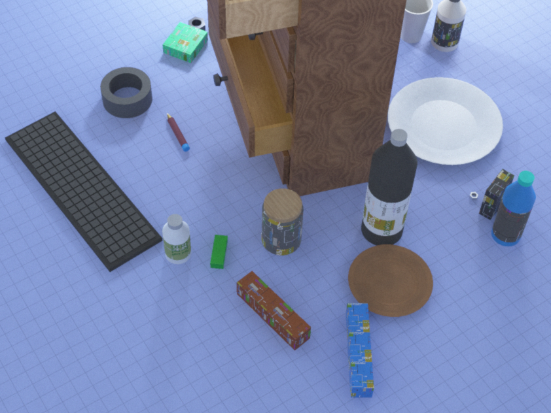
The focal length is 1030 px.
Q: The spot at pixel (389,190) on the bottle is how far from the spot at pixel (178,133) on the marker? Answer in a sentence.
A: The 3D distance between the spot at pixel (178,133) on the marker and the spot at pixel (389,190) on the bottle comes to 1.8 ft.
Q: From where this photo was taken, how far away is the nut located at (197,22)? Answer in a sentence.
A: The distance from the camera to the nut located at (197,22) is 8.2 ft.
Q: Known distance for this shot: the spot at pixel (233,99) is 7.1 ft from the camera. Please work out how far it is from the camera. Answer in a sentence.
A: The camera is separated from the spot at pixel (233,99) by 7.1 ft.
